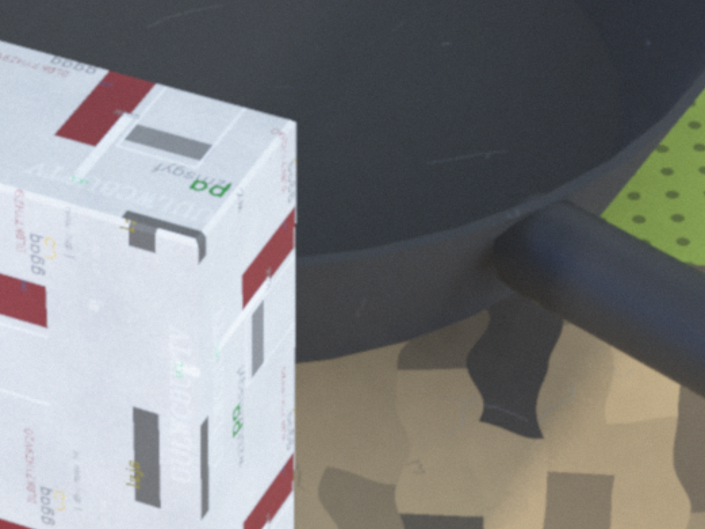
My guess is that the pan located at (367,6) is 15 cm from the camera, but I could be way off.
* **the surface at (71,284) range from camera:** 68.4 cm.
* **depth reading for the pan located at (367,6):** 100.6 cm.
